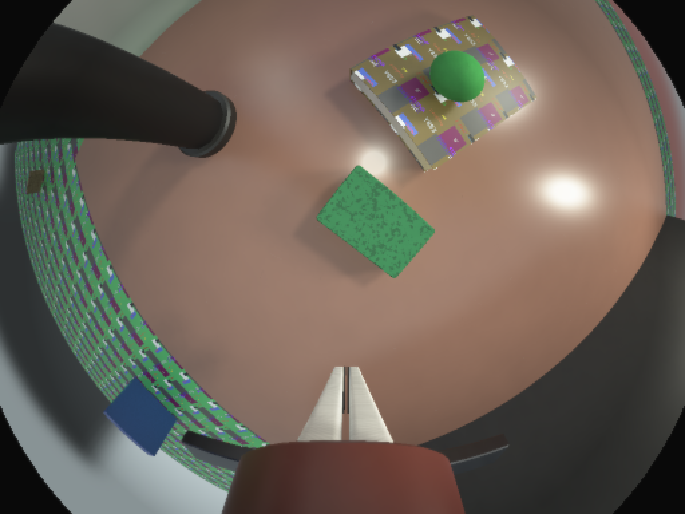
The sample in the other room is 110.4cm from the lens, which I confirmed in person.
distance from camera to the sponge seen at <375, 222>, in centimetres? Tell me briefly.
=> Roughly 23.2cm.
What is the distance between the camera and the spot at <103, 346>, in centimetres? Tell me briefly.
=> 129cm or so.
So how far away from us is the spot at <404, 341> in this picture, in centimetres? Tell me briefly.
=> 31.2cm.
